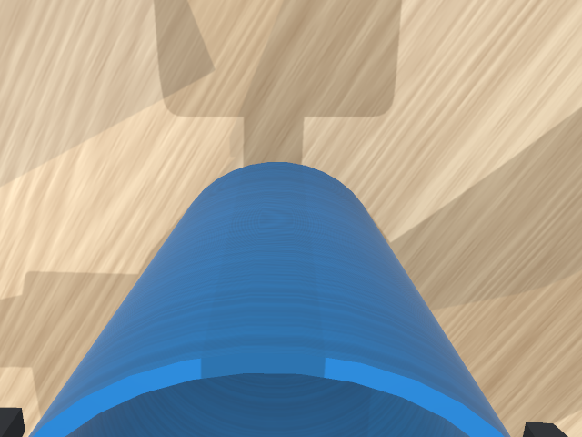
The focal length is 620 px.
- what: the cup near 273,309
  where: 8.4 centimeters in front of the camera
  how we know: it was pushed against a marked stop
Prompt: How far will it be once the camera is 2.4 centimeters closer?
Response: 6 centimeters

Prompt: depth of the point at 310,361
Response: 7.4 centimeters

